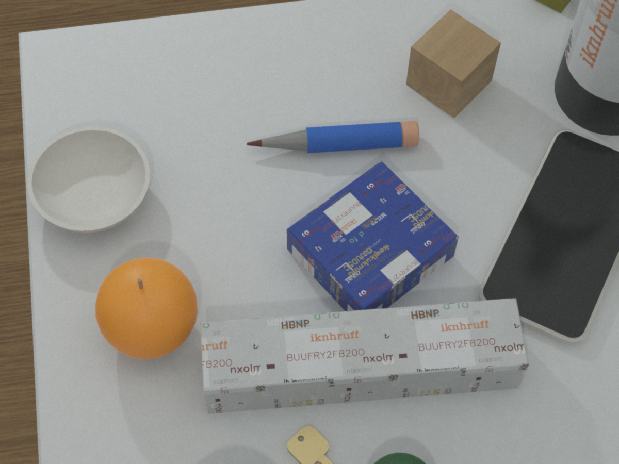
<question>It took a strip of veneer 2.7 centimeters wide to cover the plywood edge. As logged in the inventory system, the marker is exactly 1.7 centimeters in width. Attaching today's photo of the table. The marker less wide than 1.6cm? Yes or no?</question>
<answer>No</answer>
